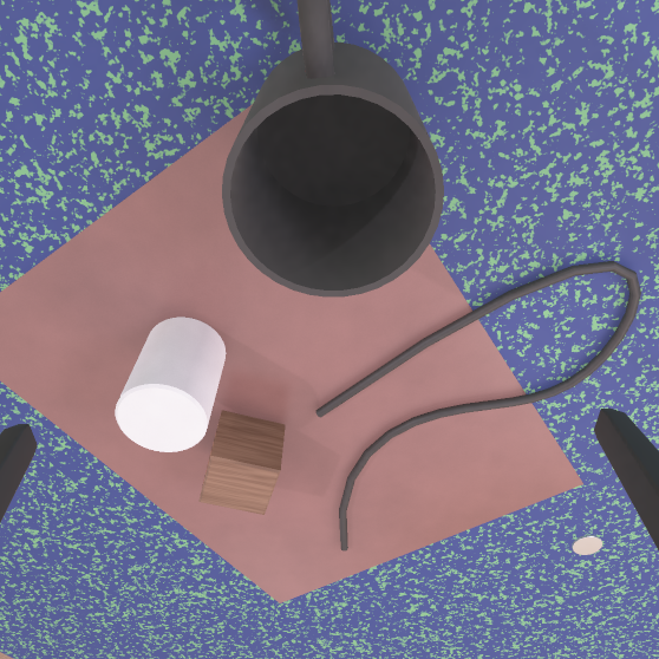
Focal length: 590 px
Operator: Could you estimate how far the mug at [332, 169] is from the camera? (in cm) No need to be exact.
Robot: Depth: 29 cm.
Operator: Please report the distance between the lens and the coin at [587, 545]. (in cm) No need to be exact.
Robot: About 46 cm from the camera.
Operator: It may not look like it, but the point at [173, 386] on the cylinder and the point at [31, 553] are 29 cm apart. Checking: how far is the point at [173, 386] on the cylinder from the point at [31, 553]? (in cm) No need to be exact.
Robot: 29 cm, as you mentioned.
